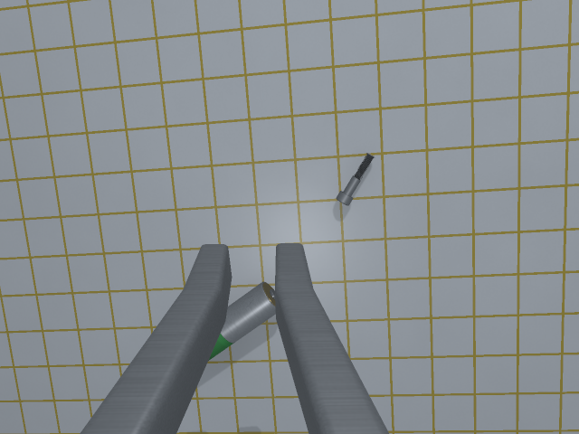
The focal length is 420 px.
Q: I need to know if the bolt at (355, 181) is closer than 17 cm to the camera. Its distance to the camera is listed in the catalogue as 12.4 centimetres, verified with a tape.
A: yes
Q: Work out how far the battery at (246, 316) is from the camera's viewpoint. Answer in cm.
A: 12.6 cm
